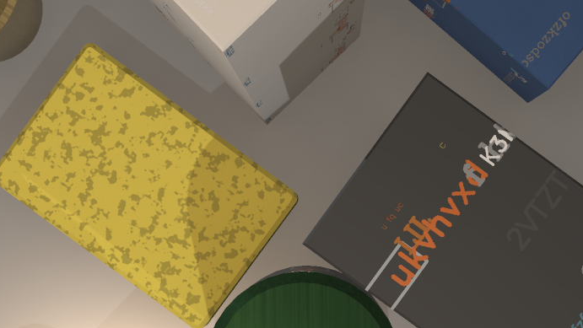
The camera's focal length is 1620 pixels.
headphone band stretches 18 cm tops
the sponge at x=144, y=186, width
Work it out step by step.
Depth ≈ 68.2 cm
Edge pixels: (94, 254), (195, 118)
Apparent size = √((195 - 94)² + (254 - 118)²) = 169 px
Real size = depth · apparent size / focal length = 68.2 · 169 / 1620 = 7.1 cm
